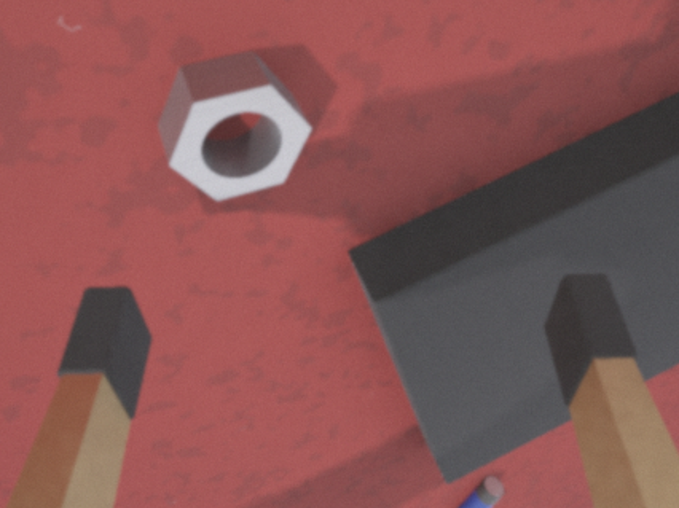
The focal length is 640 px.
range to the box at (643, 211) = 7.6in
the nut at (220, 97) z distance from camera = 4.7in
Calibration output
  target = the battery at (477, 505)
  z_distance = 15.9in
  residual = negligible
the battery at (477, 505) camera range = 15.9in
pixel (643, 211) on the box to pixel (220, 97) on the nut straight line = 5.4in
